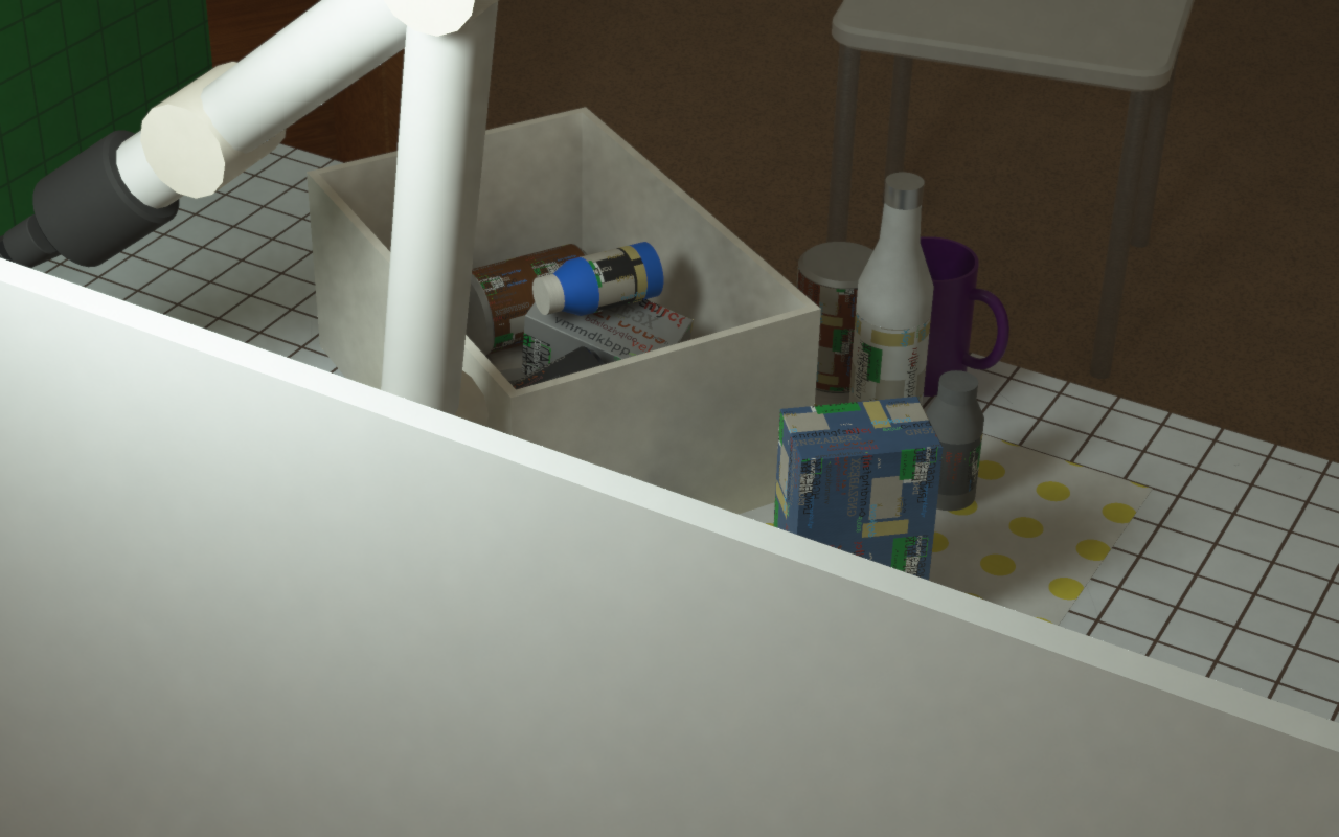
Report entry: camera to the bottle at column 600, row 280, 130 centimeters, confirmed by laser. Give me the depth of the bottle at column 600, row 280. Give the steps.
Depth ~ 130.0 cm (from the question)
Answer: 130.0 cm
